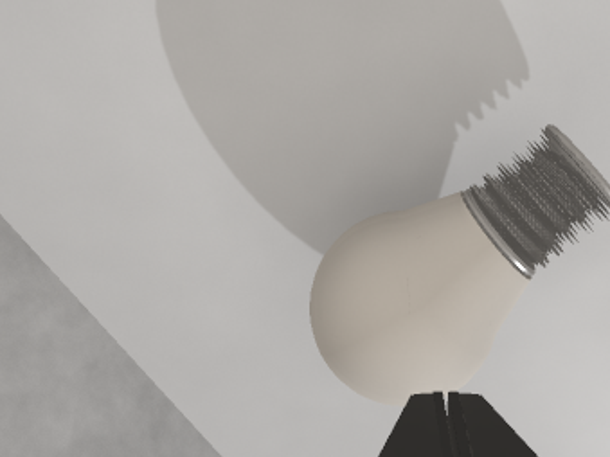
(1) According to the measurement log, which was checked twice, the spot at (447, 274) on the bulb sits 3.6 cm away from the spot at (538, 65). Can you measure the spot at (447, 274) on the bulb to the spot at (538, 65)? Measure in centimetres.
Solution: 3.6 cm.
